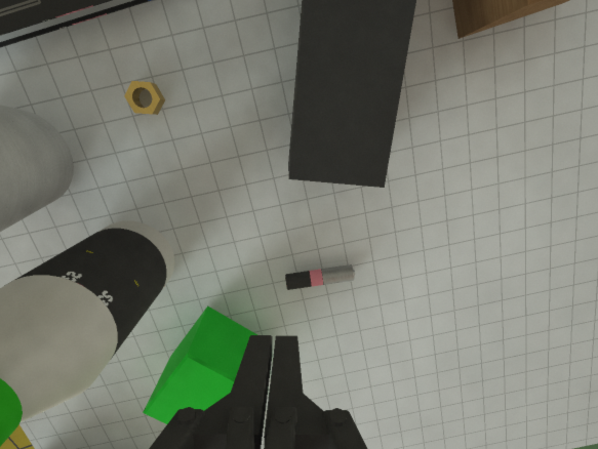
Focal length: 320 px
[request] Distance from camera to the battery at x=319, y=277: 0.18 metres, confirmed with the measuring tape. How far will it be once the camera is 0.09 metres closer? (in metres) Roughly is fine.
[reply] 0.09 metres
